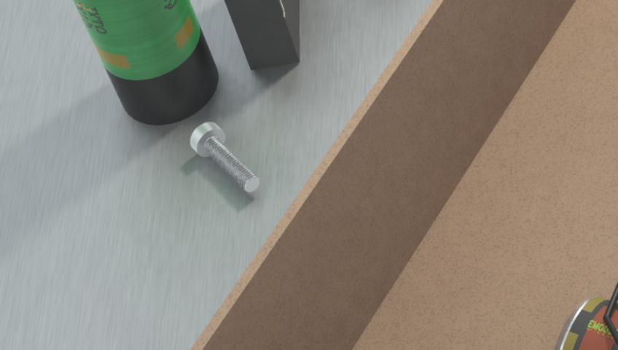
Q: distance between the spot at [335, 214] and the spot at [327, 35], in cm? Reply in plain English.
The distance from the spot at [335, 214] to the spot at [327, 35] is 22.7 cm.
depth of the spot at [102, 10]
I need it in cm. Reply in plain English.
Measured from the camera, the spot at [102, 10] is 94.6 cm away.
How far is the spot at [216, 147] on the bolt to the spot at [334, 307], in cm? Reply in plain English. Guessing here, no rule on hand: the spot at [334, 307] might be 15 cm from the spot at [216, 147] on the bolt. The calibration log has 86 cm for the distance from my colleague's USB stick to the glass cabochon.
Between the spot at [216, 147] on the bolt and the spot at [334, 307], the distance is 15.9 cm.
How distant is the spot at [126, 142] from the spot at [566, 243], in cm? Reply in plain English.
The Euclidean distance from the spot at [566, 243] to the spot at [126, 142] measures 27.1 cm.
